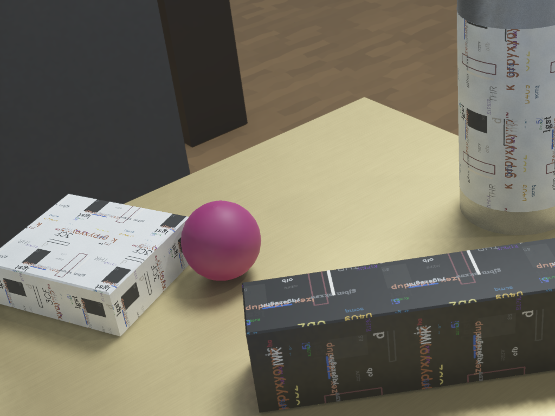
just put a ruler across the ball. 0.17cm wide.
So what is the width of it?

0.17cm can't be right. It looks like about 4.2cm.

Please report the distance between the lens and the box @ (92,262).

around 47cm

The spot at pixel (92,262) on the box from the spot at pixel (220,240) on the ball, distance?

around 6.8cm

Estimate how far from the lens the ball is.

around 46.4cm

